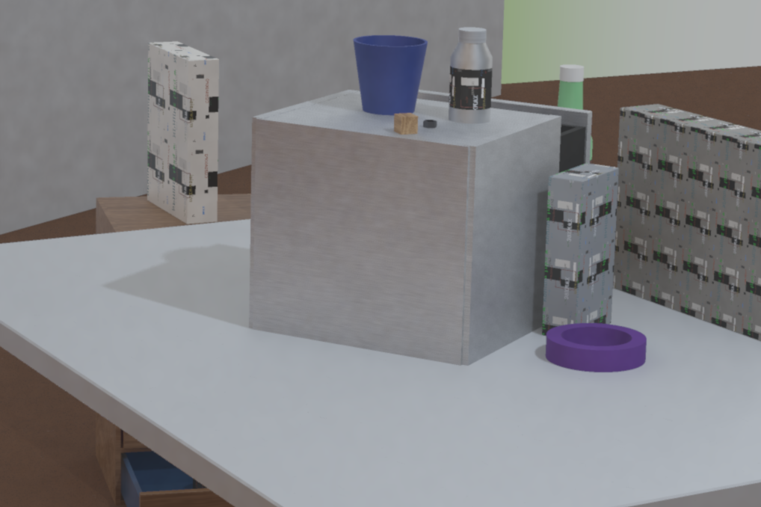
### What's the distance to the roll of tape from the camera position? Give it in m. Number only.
2.6

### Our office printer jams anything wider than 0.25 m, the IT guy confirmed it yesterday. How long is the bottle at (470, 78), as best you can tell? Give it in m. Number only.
0.1

